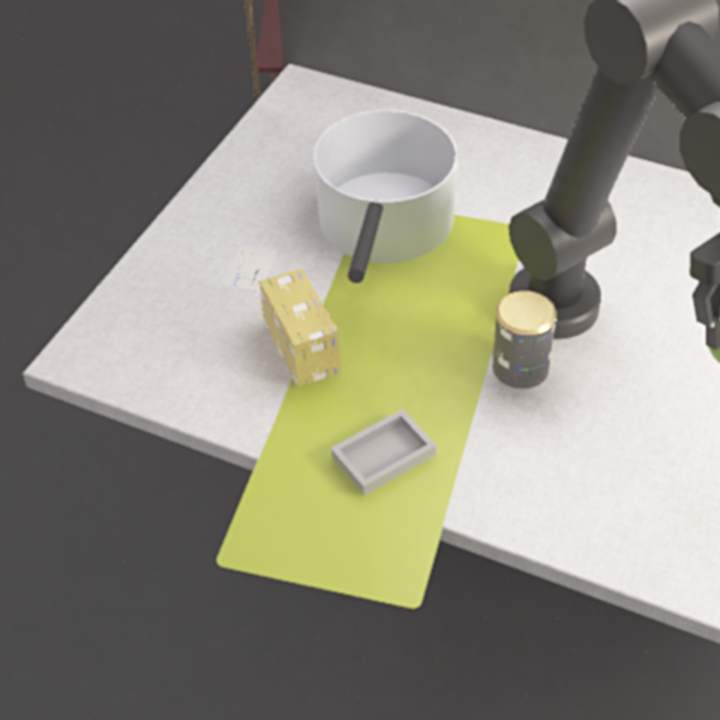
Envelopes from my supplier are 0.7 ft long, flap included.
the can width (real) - 0.2 ft.
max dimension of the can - 0.4 ft.
